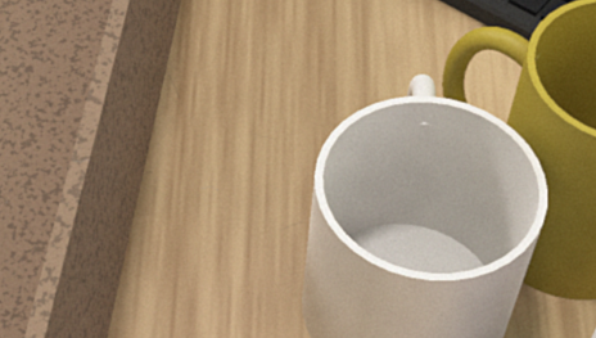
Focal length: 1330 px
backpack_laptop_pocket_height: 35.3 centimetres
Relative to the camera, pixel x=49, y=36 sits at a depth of 68.1 centimetres.
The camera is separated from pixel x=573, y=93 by 60.9 centimetres.
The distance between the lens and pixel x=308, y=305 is 57.1 centimetres.
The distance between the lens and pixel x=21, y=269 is 59.2 centimetres.
